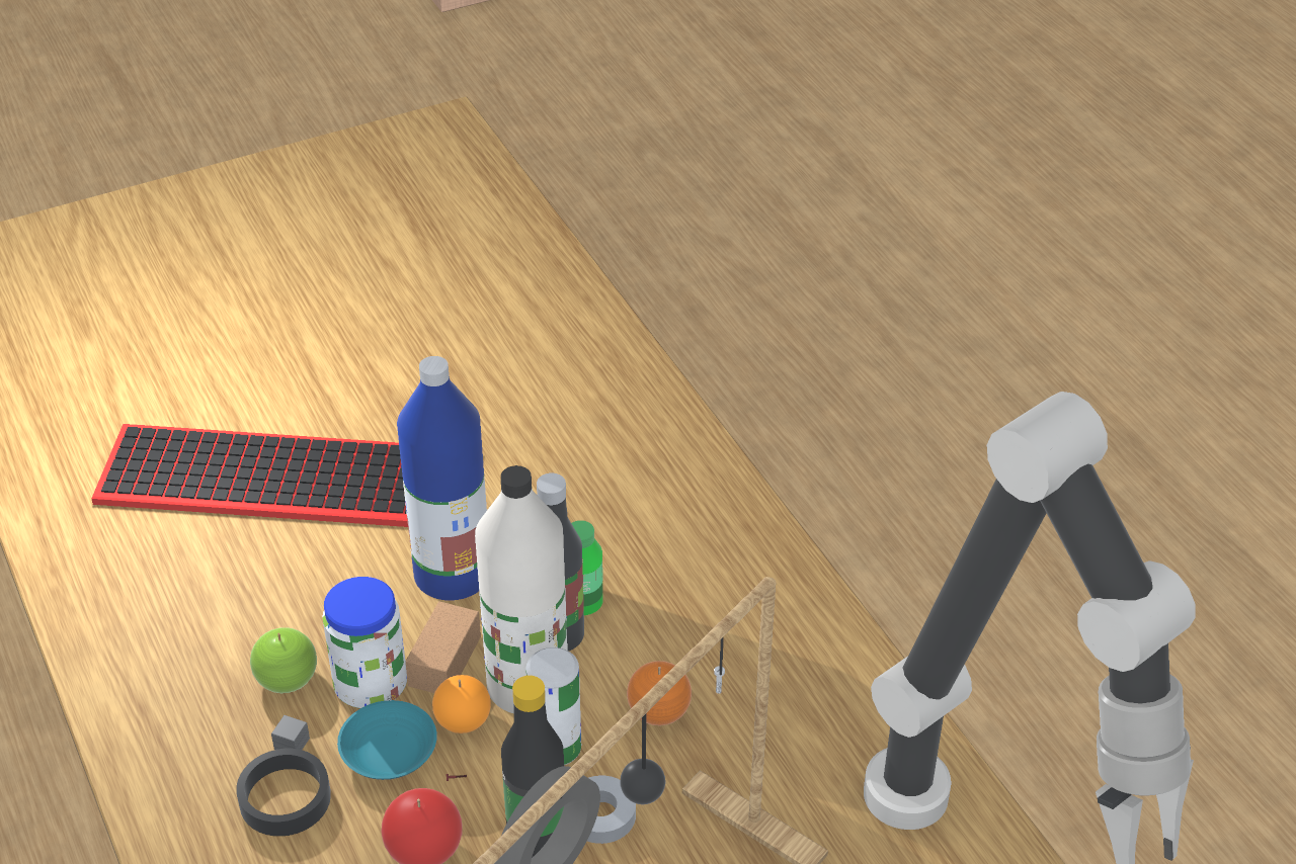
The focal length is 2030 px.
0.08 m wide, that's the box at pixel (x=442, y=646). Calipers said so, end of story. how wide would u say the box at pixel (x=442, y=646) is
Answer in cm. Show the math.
Real span = 8.0 cm (given)
Answer: 8.0 cm
